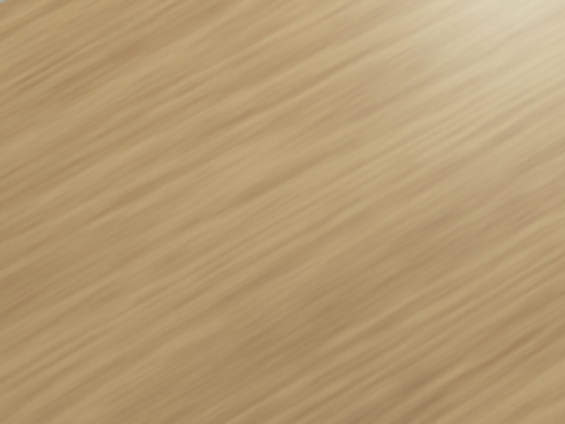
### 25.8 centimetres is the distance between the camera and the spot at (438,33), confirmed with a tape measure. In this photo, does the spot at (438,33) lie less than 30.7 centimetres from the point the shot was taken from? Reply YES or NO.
YES

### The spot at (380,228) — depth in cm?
24.1 centimetres

